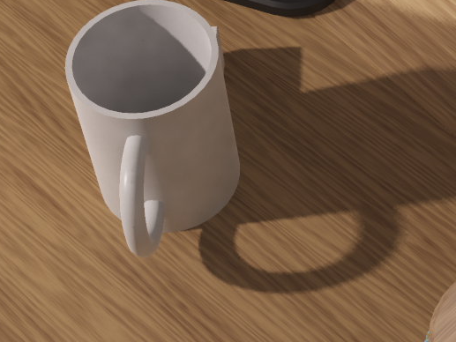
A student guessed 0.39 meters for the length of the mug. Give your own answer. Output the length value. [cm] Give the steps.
Depth: about 71.6 cm
Opposite edges: (124, 3), (193, 227)
Size in the image = sqrt((193 - 124)^2 + (227 - 3)^2) = 234 px
Focal length: about 1620 px
Physical size = depth * size in the image / focal length = 71.6 * 234 / 1620 = 10.3 cm
